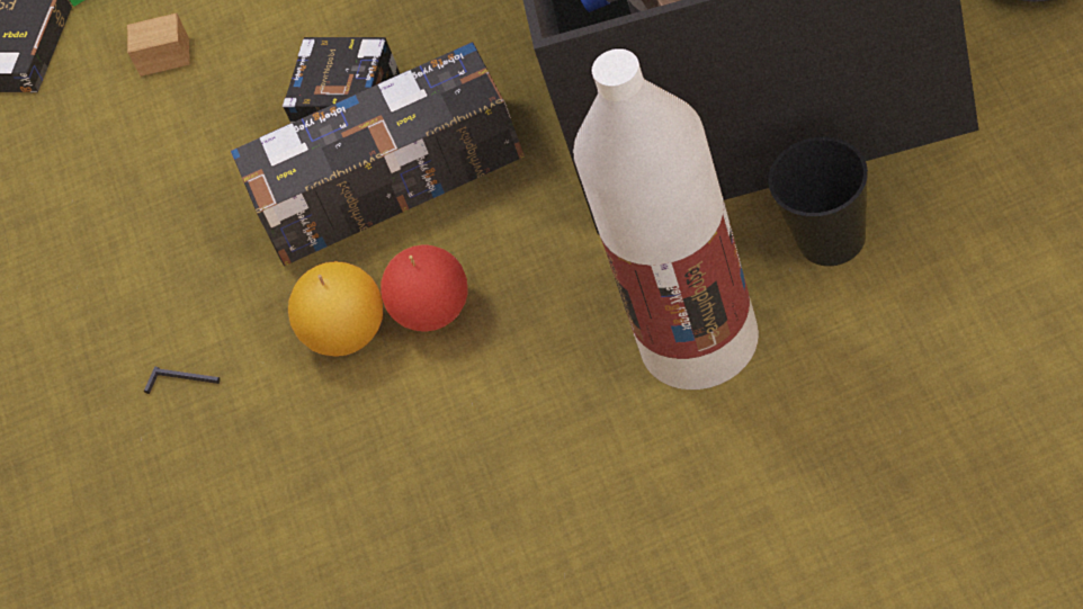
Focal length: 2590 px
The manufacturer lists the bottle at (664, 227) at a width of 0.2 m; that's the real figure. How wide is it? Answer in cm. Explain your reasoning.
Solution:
Real size = 20.0 cm, as given
So the width is 20.0 cm.
